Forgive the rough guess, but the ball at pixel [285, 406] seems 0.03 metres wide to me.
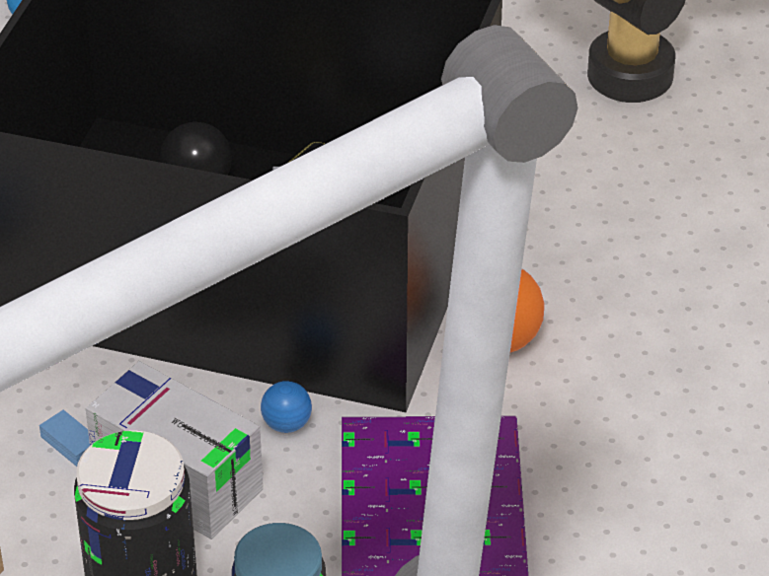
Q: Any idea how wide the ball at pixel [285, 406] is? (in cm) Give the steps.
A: Depth: about 198.1 cm
Endpoints: (261, 406), (311, 406)
Apparent size = 311 - 261 = 50 px
Focal length: about 2400 px
Physical size = depth * apparent size / focal length = 198.1 * 50 / 2400 = 4.1 cm
